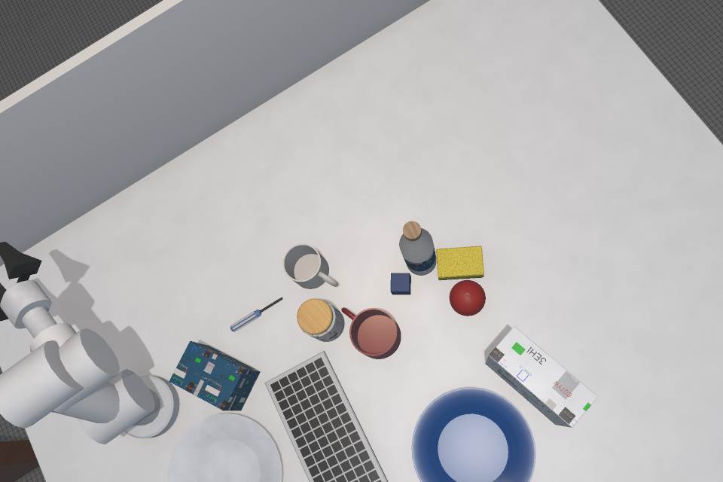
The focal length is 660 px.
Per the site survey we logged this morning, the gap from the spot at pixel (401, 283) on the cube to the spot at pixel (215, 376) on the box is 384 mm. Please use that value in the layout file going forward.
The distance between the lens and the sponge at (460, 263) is 1251 mm.
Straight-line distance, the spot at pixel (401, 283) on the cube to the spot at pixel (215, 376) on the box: 384 mm.
